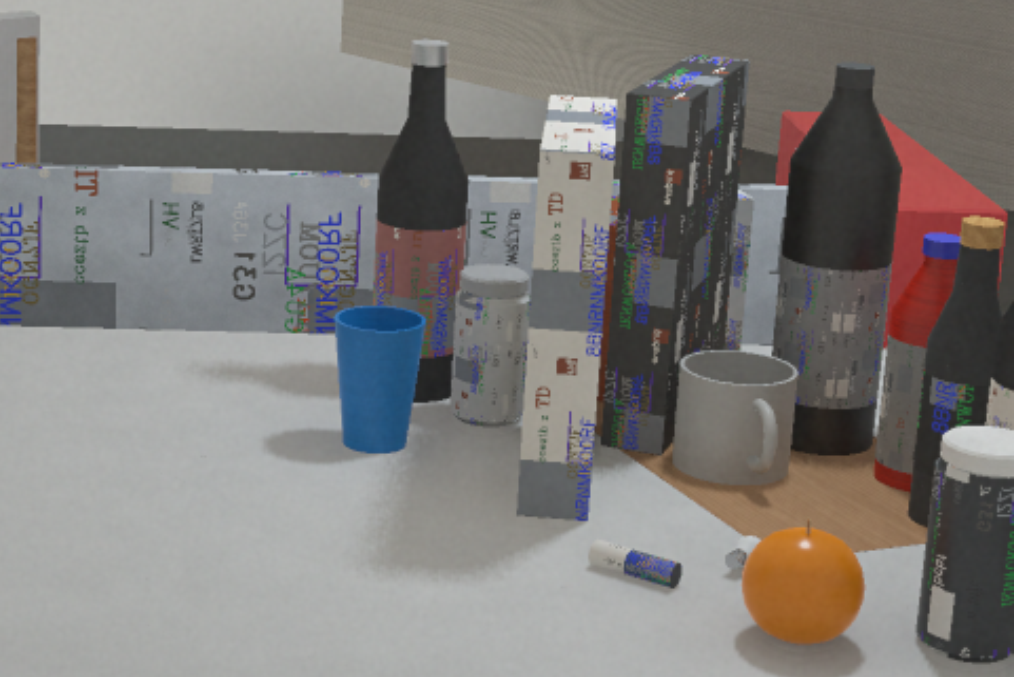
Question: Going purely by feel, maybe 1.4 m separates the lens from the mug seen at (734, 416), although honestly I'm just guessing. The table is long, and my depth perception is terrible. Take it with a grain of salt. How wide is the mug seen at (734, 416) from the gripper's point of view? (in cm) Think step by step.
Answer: Depth ≈ 183.6 cm
Edges: (677, 412), (791, 422)
Size in the image = √((791 − 677)² + (422 − 412)²) = 114 px
Focal length ≈ 2360 px
True size = depth × size in the image ÷ focal length = 183.6 × 114 ÷ 2360 = 8.9 cm
